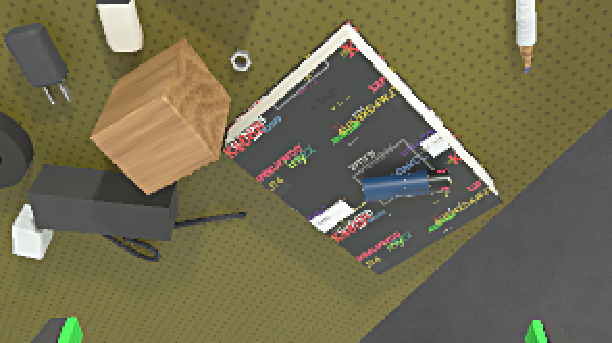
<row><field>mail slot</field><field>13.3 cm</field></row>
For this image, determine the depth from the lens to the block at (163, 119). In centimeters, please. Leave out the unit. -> 38.2
